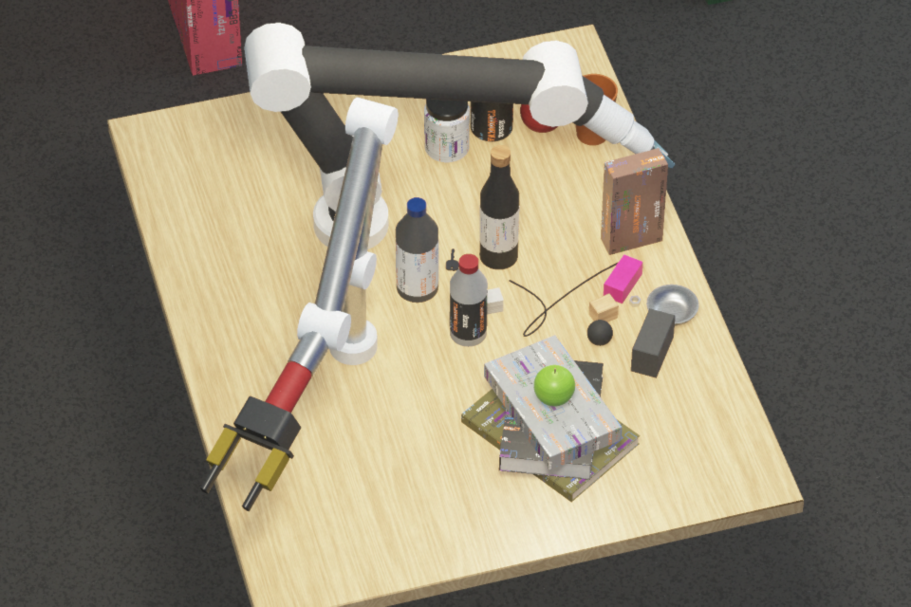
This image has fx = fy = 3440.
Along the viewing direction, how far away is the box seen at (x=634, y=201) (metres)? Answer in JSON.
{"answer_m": 5.24}
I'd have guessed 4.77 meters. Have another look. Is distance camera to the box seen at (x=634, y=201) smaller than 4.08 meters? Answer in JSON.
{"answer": false}
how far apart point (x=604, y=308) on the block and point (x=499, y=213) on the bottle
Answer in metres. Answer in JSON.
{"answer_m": 0.21}
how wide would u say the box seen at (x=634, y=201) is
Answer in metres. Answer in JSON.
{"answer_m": 0.1}
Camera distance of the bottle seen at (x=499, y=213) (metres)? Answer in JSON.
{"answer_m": 5.2}
